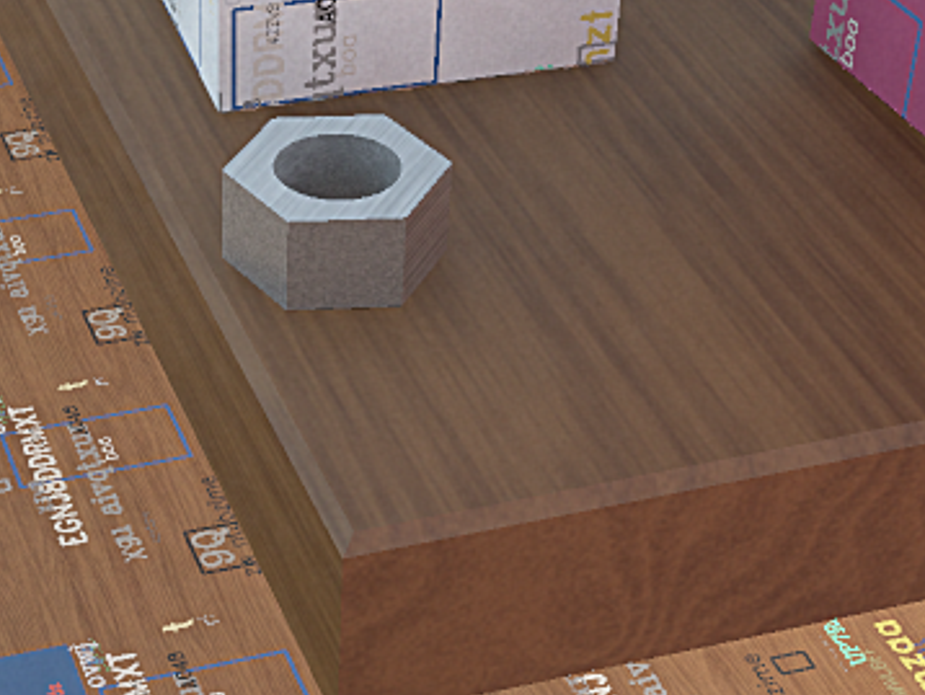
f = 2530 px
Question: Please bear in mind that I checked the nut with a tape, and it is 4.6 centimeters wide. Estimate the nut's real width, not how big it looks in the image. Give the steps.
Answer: True size = 4.6 cm (as stated)
There's nothing to calculate: the width is 4.6 cm.
